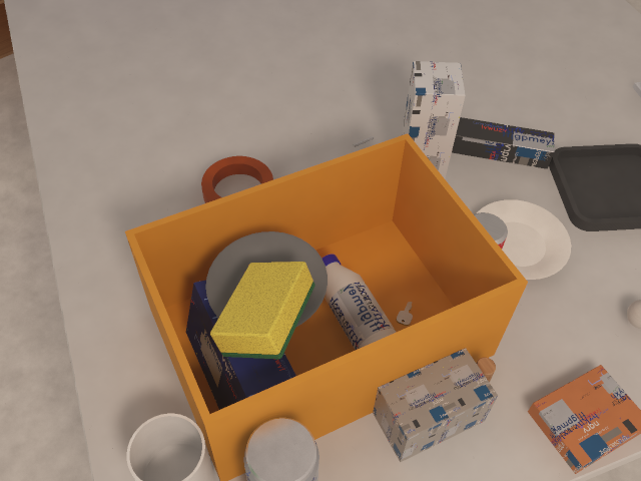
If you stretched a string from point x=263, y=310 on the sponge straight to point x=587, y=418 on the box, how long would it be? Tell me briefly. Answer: Roughly 41 centimetres in a straight line.
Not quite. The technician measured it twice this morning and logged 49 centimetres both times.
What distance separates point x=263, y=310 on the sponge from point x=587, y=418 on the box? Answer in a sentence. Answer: That's given as 49 centimetres.
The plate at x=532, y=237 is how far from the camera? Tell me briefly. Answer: 120 centimetres from the camera.
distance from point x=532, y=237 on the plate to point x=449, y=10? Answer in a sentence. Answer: I get 68 centimetres.
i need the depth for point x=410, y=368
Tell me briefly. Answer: Depth: 94 centimetres.
